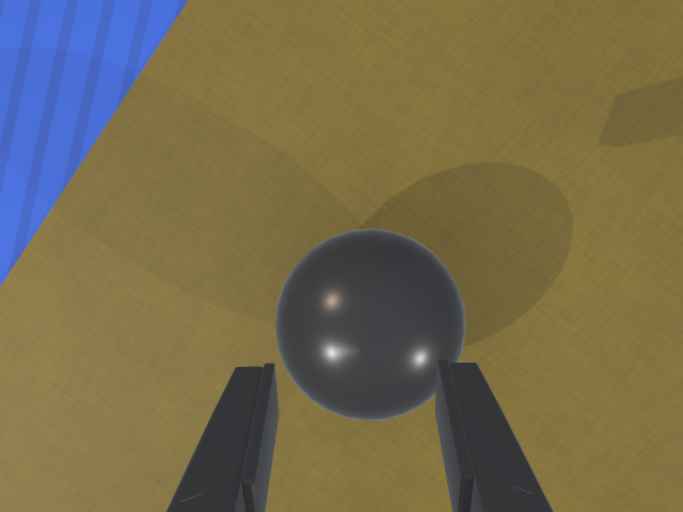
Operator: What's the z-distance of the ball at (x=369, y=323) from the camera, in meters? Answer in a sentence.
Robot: The range from the camera to the ball at (x=369, y=323) is 0.159 meters.
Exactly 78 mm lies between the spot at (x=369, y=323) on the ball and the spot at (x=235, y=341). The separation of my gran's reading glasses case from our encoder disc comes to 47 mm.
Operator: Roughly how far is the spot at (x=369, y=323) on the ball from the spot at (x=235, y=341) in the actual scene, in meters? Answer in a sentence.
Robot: From the spot at (x=369, y=323) on the ball to the spot at (x=235, y=341) it is 0.078 meters.
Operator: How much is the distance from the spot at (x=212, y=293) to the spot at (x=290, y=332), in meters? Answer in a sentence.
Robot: The 3D distance between the spot at (x=212, y=293) and the spot at (x=290, y=332) comes to 0.059 meters.
